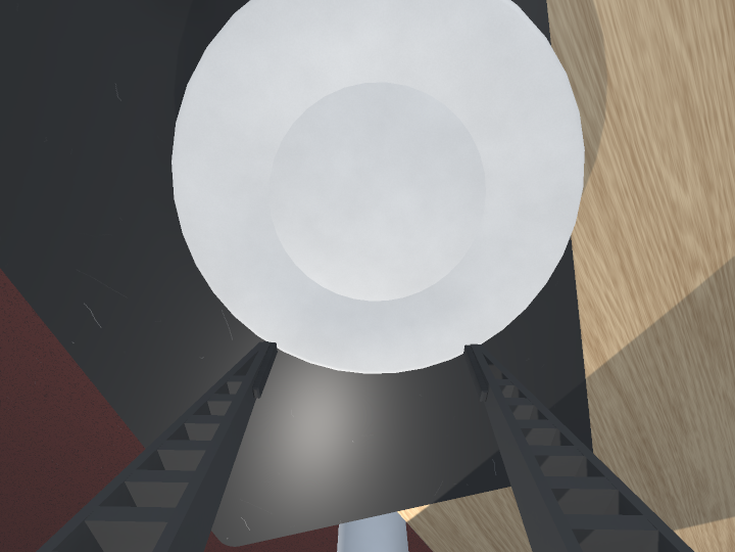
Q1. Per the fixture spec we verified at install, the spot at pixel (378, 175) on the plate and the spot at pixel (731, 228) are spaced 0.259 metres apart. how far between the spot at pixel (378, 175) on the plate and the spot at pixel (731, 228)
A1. 0.259 metres

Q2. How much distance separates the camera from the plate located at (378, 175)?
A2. Around 0.231 metres

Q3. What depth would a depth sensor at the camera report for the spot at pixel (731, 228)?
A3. Around 0.252 metres

